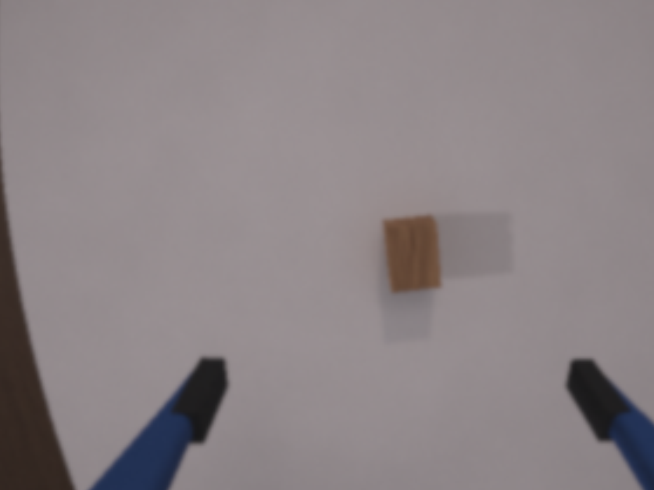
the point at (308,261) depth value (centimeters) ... 27.9
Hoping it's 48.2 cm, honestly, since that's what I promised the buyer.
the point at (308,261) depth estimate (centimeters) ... 27.9
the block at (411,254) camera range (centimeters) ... 25.5
